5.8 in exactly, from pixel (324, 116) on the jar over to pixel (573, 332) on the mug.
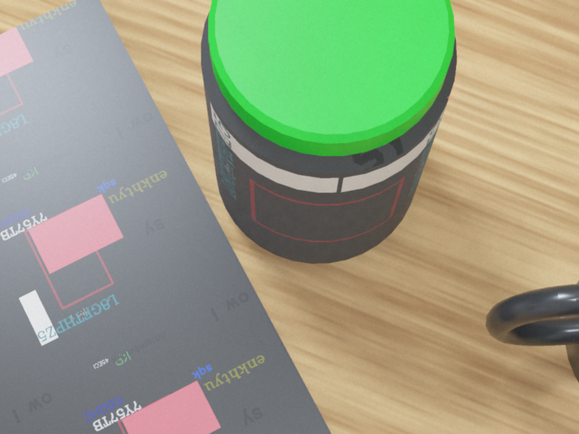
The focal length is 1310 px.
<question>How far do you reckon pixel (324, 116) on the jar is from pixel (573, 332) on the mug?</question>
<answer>5.8 in.</answer>
